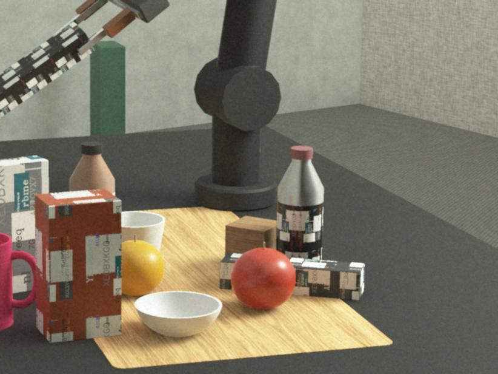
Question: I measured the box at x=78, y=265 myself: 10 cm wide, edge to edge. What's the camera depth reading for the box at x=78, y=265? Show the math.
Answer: Physical size = 10.0 cm (given)
Edge pixels: (36, 266), (121, 265)
Size in pixels = sqrt((121 - 36)^2 + (266 - 265)^2) = 85 px
Focal length ≈ 1590 px
Depth = focal length * physical size / size in pixels = 1590 * 10.0 / 85 = 187.1 cm
